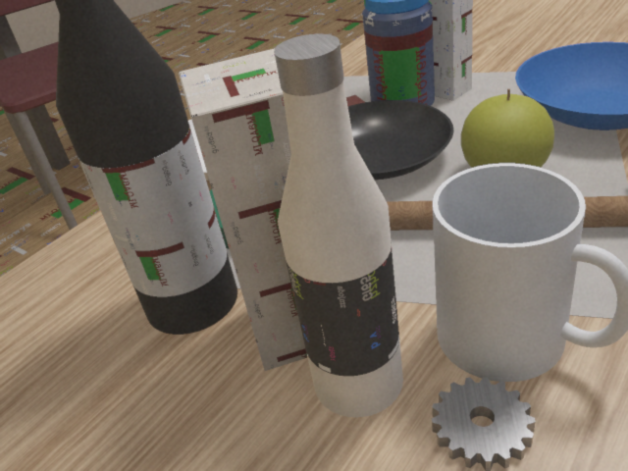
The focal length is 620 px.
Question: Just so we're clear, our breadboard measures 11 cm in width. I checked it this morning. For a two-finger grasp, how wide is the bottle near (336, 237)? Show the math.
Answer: Depth: about 32.3 cm
Edges: (279, 230), (389, 220)
Size in the image = sqrt((389 - 279)^2 + (230 - 220)^2) = 110 px
Physical size = depth * size in the image / focal length = 32.3 * 110 / 620 = 5.7 cm
